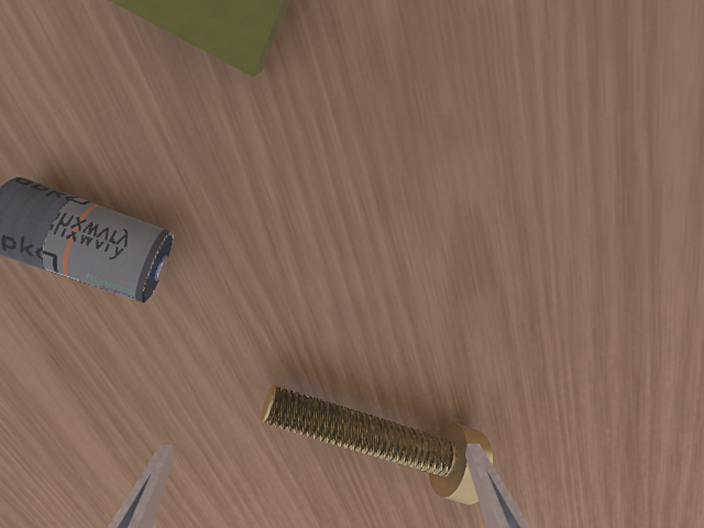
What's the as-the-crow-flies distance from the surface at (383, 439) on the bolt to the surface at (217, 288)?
0.09 meters

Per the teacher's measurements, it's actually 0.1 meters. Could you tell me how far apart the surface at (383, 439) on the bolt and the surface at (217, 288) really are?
0.1 meters

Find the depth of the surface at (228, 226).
0.18 meters

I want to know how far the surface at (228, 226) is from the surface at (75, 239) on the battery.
0.05 meters

